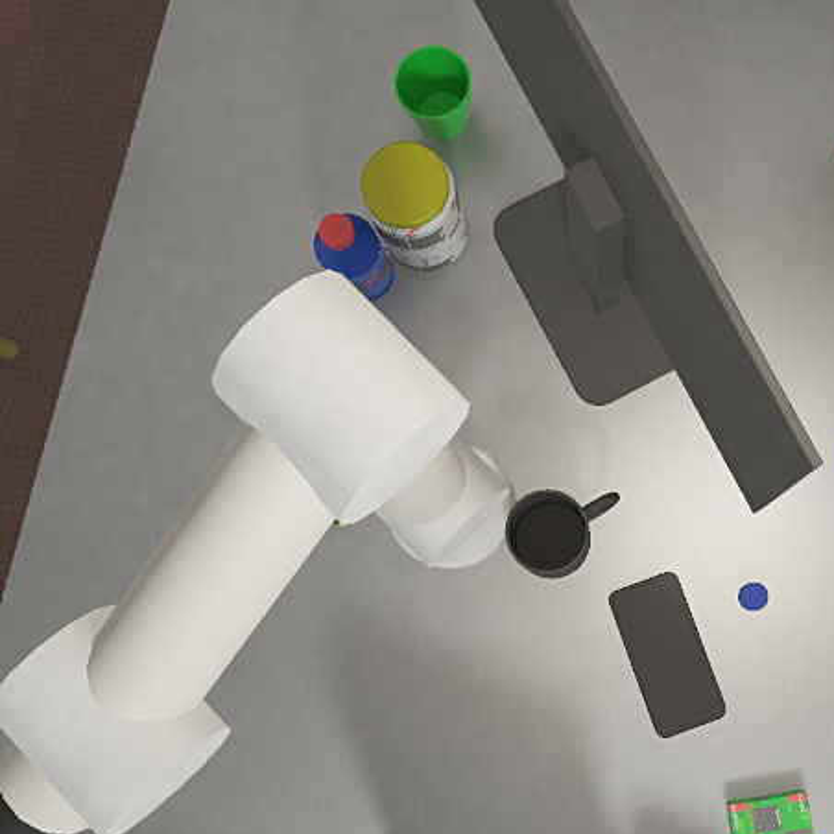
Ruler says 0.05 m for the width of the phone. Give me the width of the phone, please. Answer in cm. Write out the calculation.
Actual size = 5.0 cm (your figure)
No estimate is needed, so the answer is 5.0 cm.
